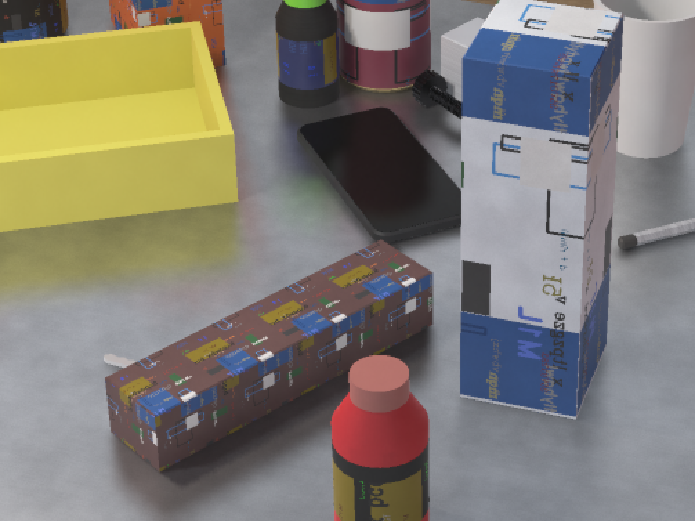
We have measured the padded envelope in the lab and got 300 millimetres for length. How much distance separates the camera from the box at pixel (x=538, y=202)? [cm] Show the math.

Real span: about 23.0 cm
Edge pixels: (523, 408), (544, 4)
Span in pixels = sqrt((544 - 523)^2 + (408 - 4)^2) = 405 px
Focal length: about 2140 px
Distance from the camera = focal length * real span / span in pixels = 2140 * 23.0 / 405 = 121.5 cm
